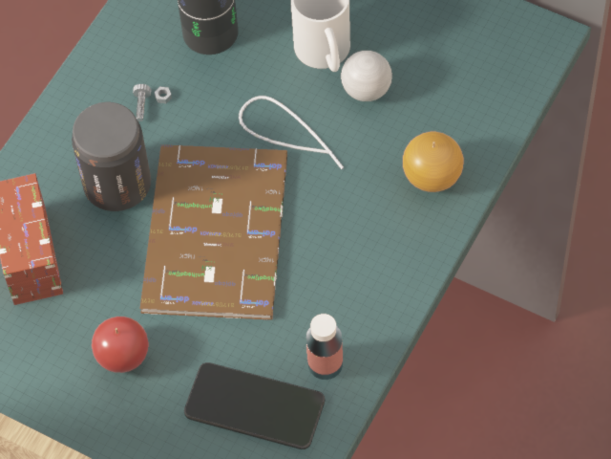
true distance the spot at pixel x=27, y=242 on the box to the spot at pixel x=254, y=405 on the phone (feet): 1
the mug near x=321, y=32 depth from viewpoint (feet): 9
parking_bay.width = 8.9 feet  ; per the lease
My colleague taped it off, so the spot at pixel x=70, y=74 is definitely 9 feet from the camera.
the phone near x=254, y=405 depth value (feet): 8
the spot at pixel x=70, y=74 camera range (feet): 9
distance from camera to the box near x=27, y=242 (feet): 8
